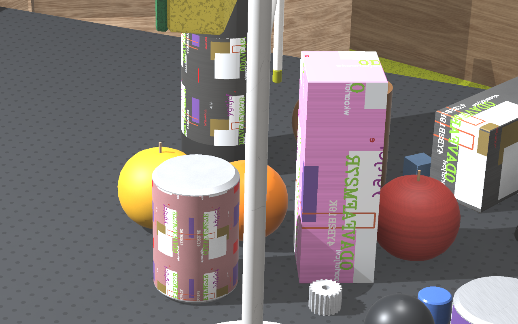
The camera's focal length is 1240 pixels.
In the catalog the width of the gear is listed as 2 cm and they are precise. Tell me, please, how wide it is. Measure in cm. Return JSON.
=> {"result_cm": 2}
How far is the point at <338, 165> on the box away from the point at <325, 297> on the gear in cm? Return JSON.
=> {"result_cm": 8.2}
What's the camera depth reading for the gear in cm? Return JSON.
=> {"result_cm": 76.3}
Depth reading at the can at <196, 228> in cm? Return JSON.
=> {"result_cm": 75.2}
